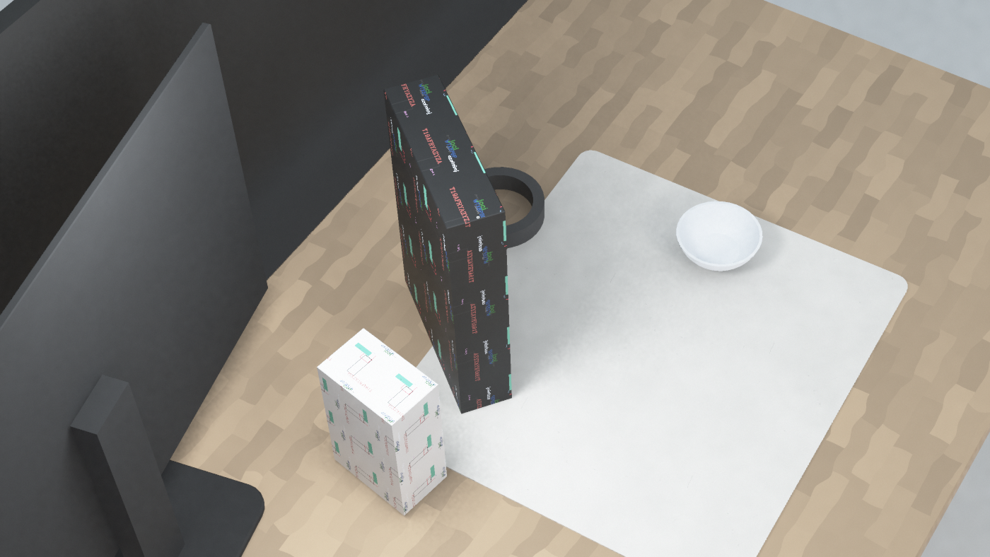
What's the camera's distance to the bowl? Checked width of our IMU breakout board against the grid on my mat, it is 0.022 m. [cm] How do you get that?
Real span ≈ 9.2 cm
Opposite edges: (677, 236), (761, 236)
Span in pixels = 761 − 677 = 84 px
Focal length ≈ 1650 px
Distance from the camera = focal length × real span / span in pixels = 1650 × 9.2 / 84 = 180.7 cm
